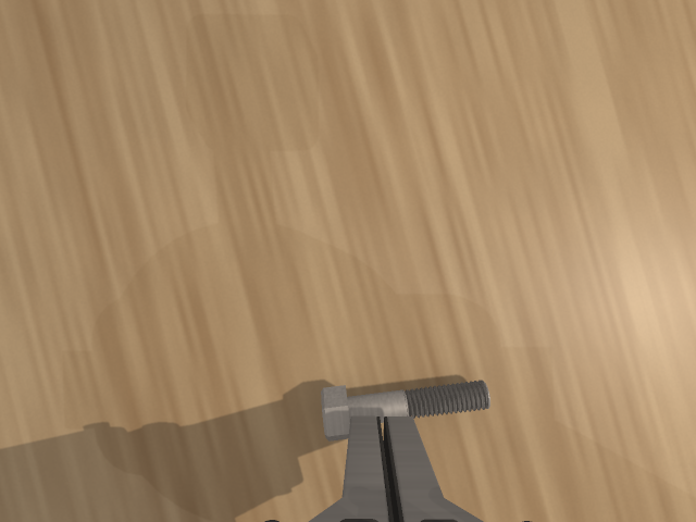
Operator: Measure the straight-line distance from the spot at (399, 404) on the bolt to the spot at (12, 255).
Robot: ~4.5 inches.
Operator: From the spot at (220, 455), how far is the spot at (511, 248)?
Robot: ~4 inches.
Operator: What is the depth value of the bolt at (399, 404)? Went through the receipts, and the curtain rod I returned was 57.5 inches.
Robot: ~4.4 inches.
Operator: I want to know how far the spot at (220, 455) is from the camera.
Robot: ~4.7 inches.
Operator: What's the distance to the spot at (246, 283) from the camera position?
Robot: ~4.8 inches.
